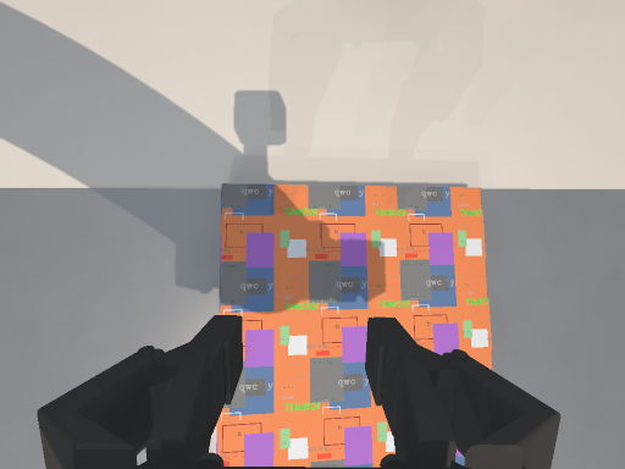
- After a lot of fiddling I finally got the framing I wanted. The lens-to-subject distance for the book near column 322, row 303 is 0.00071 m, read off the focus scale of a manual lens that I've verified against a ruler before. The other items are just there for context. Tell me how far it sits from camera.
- 0.00071 m can't be right. It looks like about 0.177 m.
